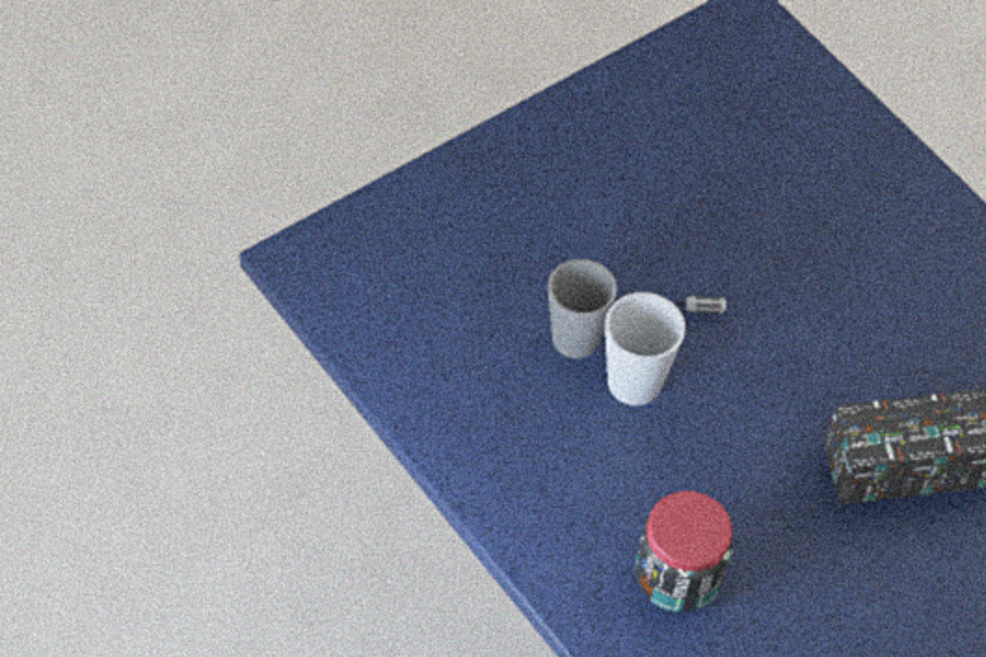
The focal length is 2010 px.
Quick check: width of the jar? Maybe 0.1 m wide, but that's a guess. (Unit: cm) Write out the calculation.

Distance ≈ 186.7 cm
Edge pixels: (640, 541), (727, 561)
Apparent size = √((727 - 640)² + (561 - 541)²) = 89 px
True size = distance · apparent size / focal length = 186.7 · 89 / 2010 = 8.3 cm
